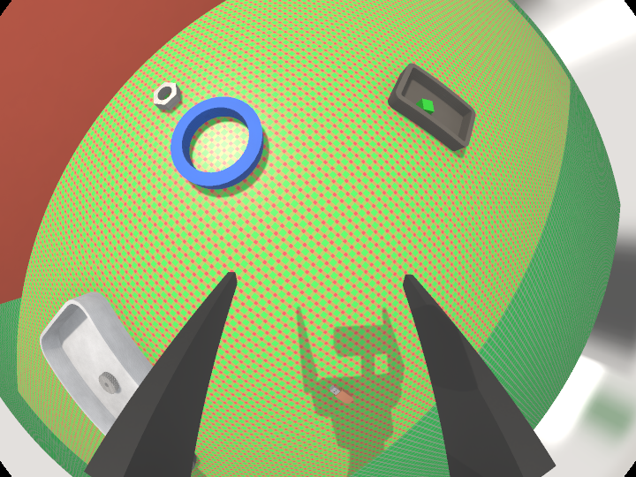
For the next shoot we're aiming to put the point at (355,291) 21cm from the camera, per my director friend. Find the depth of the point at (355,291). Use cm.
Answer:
Estimated at 27.9cm.
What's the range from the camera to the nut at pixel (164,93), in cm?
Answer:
It's about 22.6cm away.
